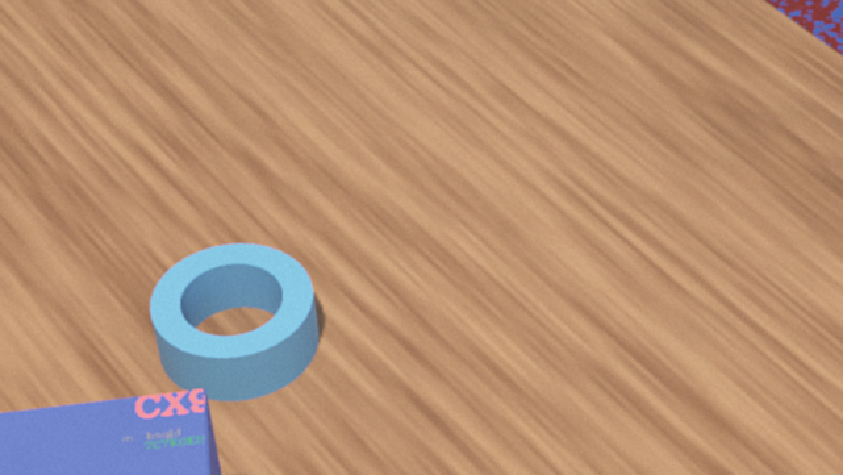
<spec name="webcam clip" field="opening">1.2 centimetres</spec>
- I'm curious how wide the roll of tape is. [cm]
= 4.9
